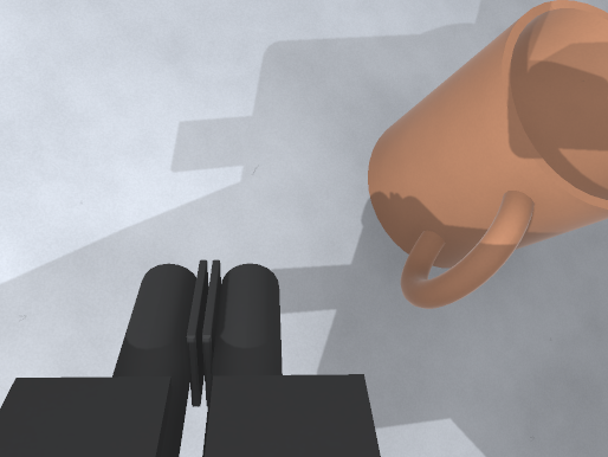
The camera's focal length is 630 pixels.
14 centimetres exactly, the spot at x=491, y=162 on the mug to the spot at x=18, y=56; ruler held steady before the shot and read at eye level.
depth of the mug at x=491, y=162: 16 centimetres
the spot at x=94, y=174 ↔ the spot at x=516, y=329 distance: 15 centimetres
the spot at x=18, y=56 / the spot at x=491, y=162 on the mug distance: 14 centimetres
